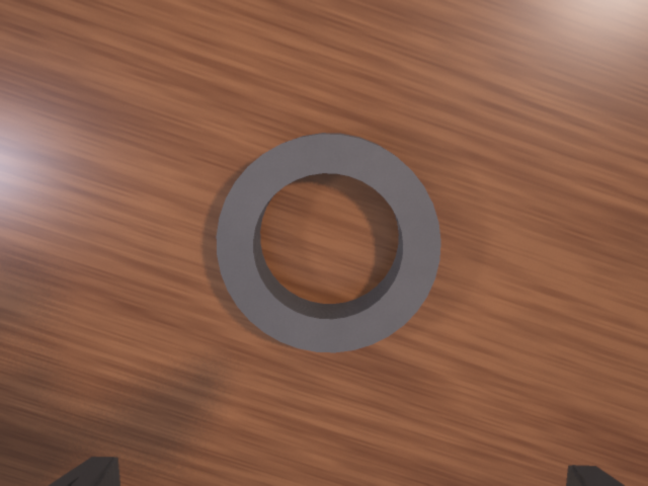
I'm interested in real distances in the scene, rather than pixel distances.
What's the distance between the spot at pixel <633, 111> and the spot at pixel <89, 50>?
About 28.1 centimetres.
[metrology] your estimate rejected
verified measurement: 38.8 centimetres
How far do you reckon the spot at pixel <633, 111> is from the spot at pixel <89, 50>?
38.8 centimetres.
